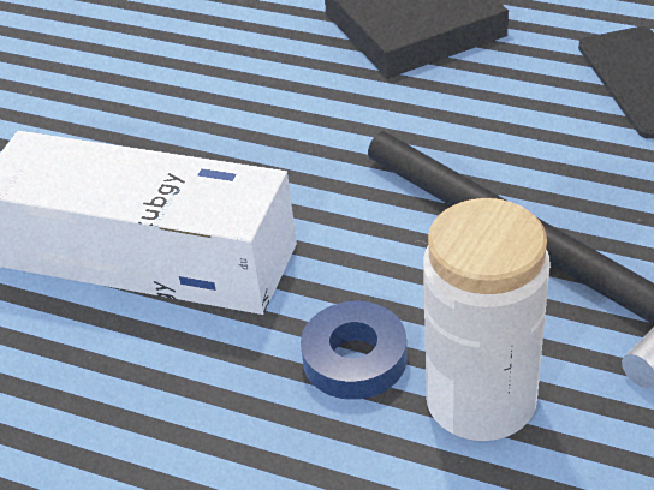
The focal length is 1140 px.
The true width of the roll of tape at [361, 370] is 69 millimetres.
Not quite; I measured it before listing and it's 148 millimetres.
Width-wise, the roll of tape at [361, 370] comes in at 148 millimetres.
